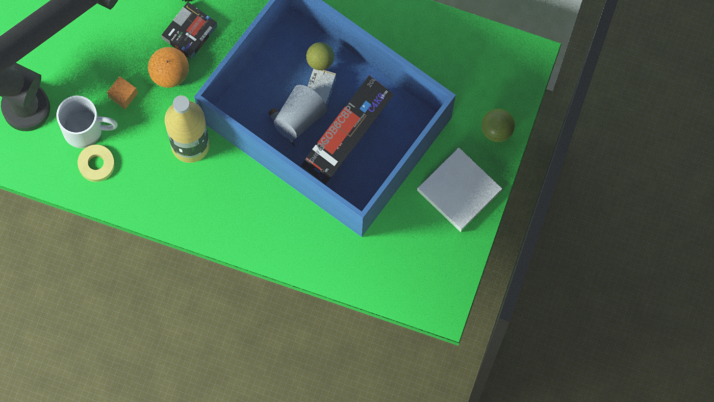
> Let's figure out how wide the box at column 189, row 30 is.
~0.08m.
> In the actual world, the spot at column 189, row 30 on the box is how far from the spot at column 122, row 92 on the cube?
~0.19m.
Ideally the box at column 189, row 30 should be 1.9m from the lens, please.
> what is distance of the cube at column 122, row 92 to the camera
~4.8m.
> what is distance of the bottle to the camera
~4.61m.
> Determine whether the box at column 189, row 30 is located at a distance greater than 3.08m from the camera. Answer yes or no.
Yes.
